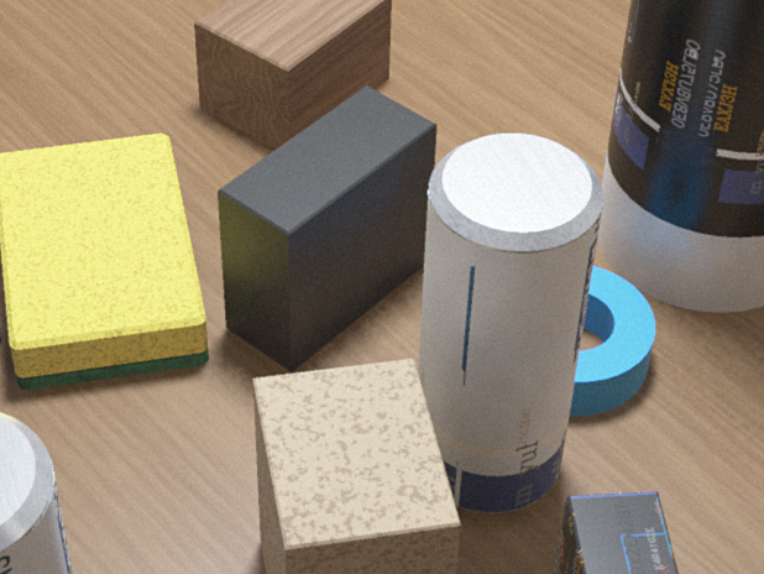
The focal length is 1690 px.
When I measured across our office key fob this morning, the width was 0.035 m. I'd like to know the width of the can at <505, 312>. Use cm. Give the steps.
Distance ≈ 53.6 cm
Edges: (421, 318), (582, 328)
Apparent size = √((582 − 421)² + (328 − 318)²) = 161 px
Real size = distance × apparent size ÷ focal length = 53.6 × 161 ÷ 1690 = 5.1 cm
